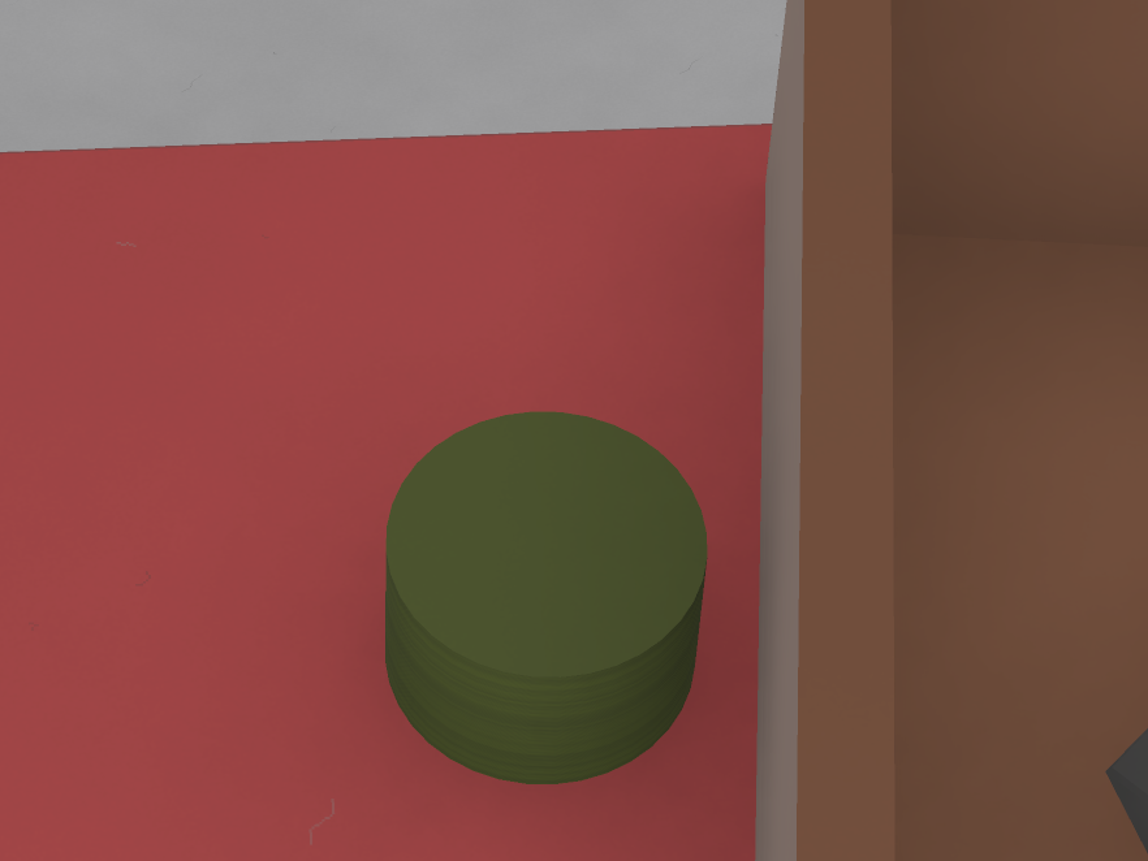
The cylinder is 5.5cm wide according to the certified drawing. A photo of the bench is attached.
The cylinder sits 79.2cm from the camera.
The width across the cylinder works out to 5.5cm.
